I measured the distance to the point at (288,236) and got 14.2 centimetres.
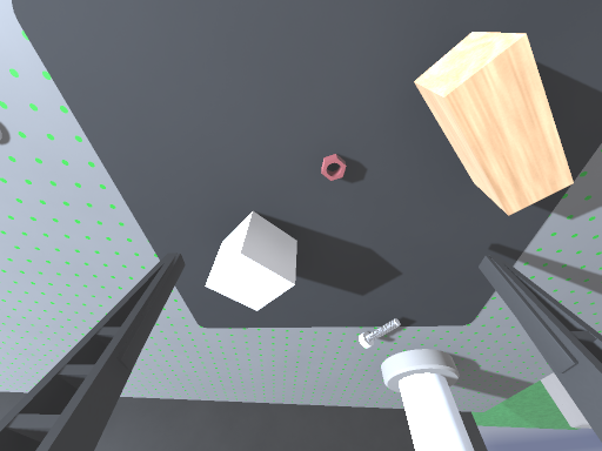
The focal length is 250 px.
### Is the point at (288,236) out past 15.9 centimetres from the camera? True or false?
False.

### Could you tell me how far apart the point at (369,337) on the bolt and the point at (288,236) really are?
12.2 centimetres.

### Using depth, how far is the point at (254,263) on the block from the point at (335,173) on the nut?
5.6 centimetres.

